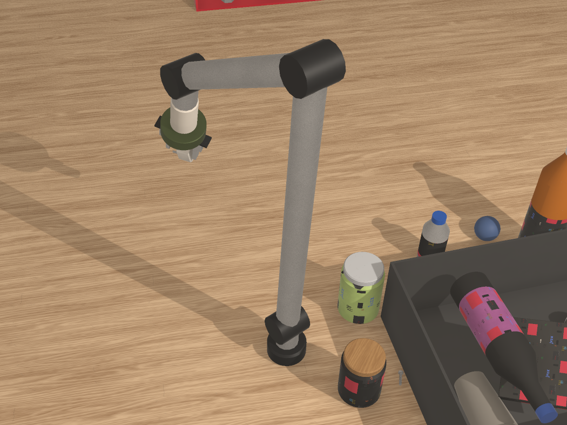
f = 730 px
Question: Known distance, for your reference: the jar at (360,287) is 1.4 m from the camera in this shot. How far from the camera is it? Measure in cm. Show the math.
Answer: Depth ~ 140.0 cm (from the question)
There's nothing to calculate: the depth is 140.0 cm.
